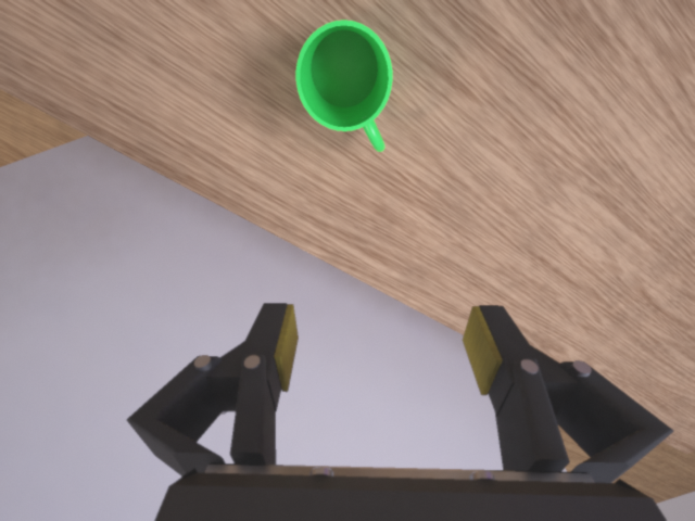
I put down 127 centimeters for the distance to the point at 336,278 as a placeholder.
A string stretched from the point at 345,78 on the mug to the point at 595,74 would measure 26 centimeters.
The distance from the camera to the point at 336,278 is 102 centimeters.
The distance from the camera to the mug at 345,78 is 32 centimeters.
